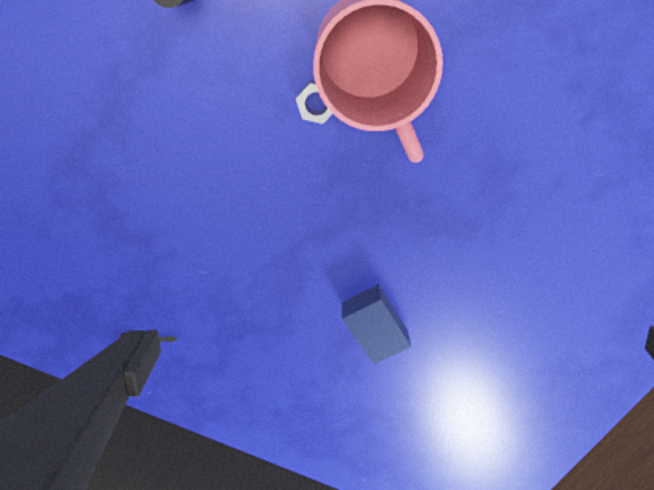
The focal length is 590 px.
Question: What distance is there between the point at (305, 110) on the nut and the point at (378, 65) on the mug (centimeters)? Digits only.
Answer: 6

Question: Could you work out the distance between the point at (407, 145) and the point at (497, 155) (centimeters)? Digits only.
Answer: 11.1

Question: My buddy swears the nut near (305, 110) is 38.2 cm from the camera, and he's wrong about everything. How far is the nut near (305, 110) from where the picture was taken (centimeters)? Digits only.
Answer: 41

